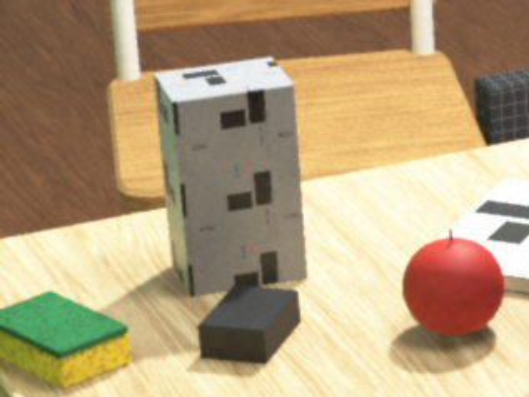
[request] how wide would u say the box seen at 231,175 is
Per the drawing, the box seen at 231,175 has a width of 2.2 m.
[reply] 2.2 m can't be right. It looks like about 0.1 m.
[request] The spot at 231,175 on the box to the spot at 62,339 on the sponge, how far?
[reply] Around 0.19 m
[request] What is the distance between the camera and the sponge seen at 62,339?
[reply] Around 2 m
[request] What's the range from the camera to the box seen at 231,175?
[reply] Around 2.1 m
